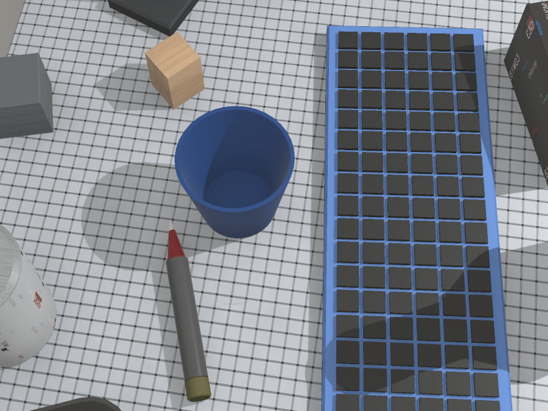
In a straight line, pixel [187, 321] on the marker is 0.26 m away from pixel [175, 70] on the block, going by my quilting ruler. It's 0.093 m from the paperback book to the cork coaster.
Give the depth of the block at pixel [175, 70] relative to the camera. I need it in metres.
about 0.914 m
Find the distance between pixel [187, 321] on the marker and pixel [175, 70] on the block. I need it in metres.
0.26 m
